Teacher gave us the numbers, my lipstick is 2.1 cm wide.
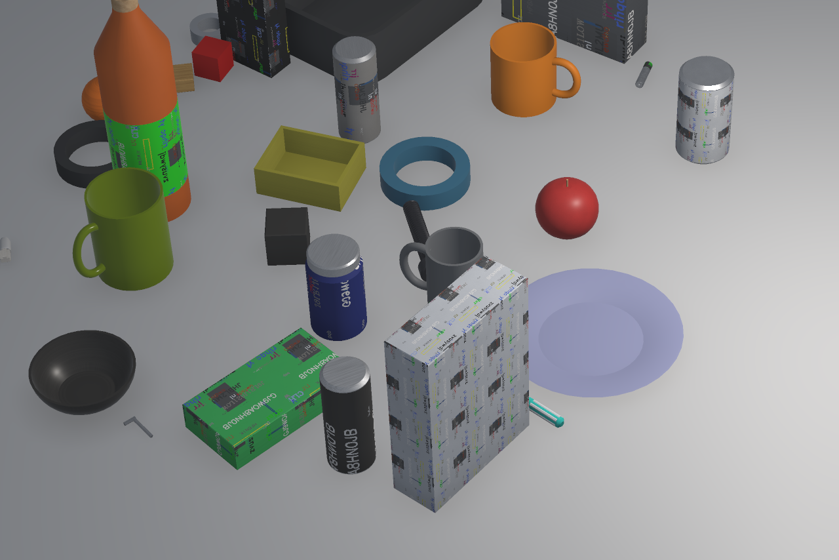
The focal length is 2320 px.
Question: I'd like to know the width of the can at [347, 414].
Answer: It measures about 5 cm.

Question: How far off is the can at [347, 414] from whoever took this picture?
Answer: 242 cm or so.

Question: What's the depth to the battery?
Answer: Close to 296 cm.

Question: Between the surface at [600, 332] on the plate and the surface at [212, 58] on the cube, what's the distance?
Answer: Looks like 67 cm.

